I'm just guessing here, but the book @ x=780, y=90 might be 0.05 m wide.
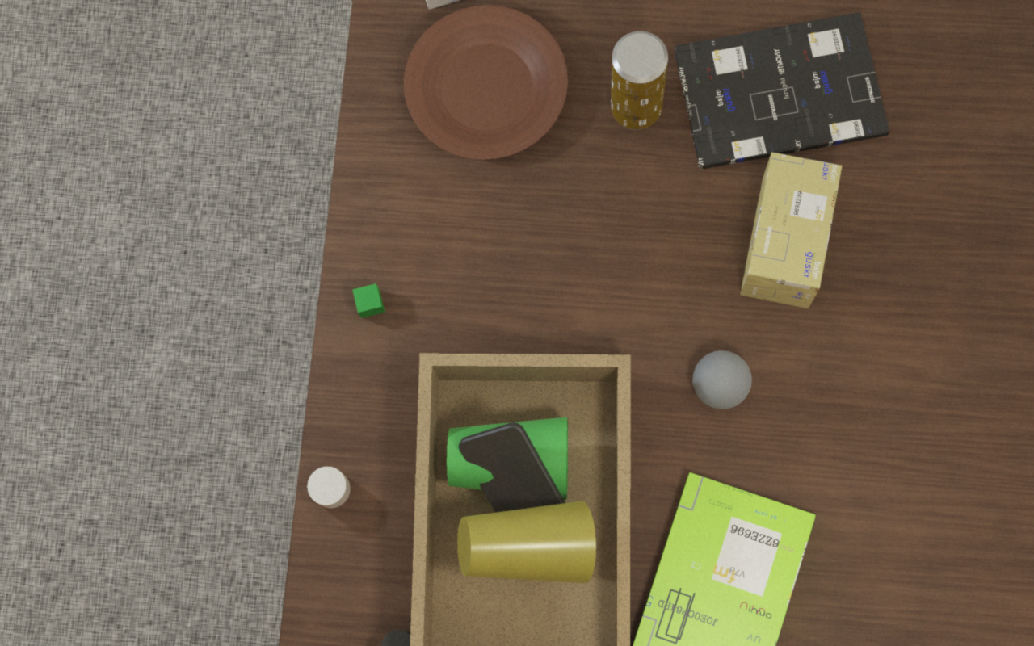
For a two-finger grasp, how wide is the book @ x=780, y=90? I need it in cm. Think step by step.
Depth ≈ 158.4 cm
Edges: (770, 28), (793, 152)
Apparent span = √((793 − 770)² + (152 − 28)²) = 126 px
Focal length ≈ 1550 px
True span = depth × apparent span ÷ focal length = 158.4 × 126 ÷ 1550 = 12.9 cm
